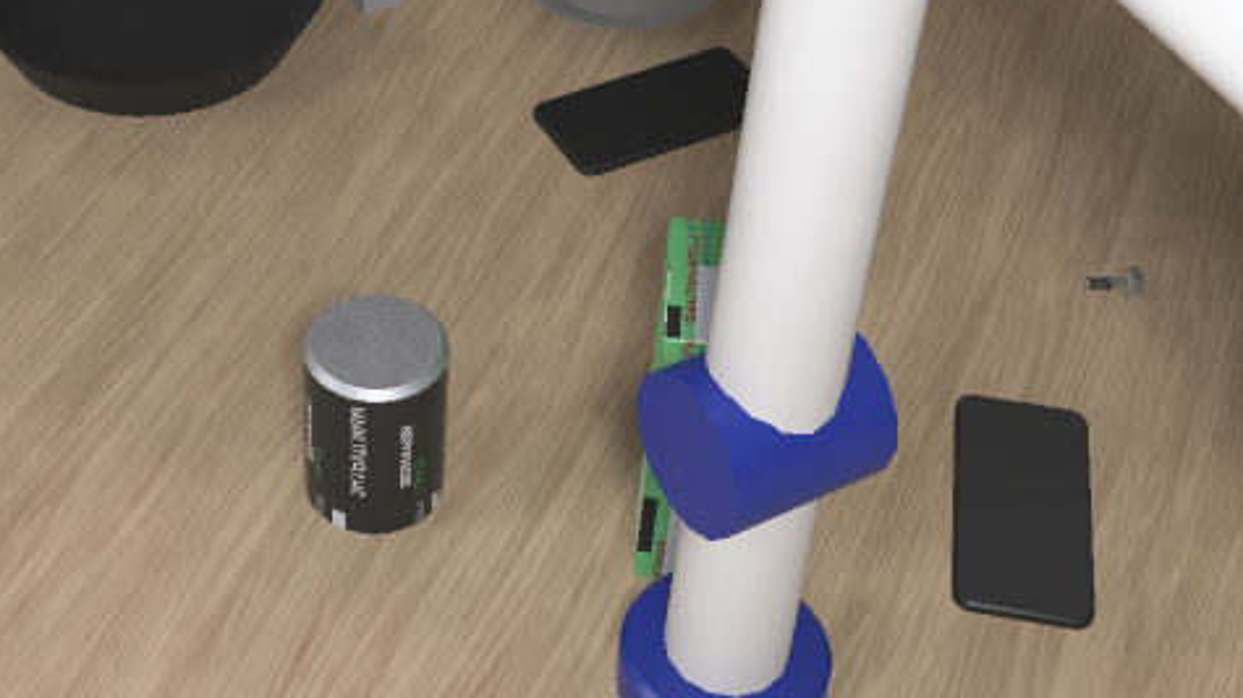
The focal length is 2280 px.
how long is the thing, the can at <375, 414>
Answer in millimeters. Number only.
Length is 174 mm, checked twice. 174
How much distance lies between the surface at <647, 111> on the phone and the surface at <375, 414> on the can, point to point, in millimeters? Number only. 544
